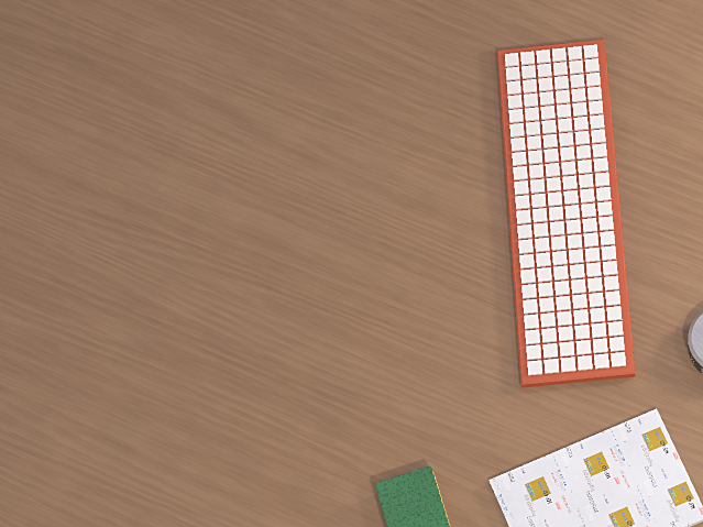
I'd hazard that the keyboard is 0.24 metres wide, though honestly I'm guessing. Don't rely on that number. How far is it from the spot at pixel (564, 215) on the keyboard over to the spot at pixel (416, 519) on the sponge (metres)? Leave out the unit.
0.41
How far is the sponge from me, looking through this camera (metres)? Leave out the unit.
2.47
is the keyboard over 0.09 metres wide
Yes.
